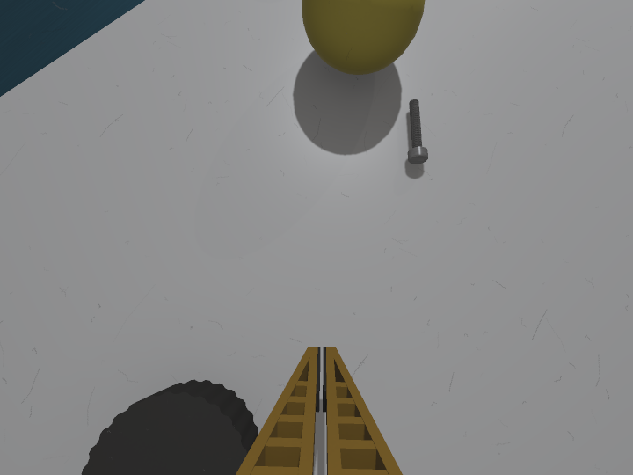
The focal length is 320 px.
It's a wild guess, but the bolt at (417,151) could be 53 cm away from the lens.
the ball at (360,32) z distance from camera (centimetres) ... 14
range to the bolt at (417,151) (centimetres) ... 15
